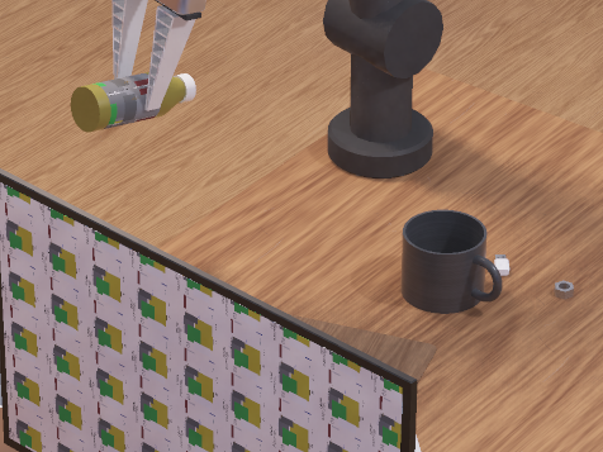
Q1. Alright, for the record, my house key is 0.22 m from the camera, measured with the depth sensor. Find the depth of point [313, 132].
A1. 4.96 m

